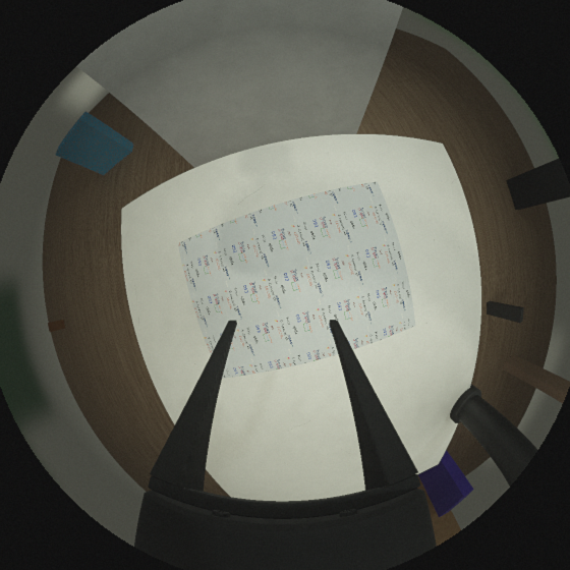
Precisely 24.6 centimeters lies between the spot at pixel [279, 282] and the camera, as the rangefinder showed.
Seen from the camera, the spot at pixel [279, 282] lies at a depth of 24.6 centimeters.
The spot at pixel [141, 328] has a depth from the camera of 27.2 centimeters.
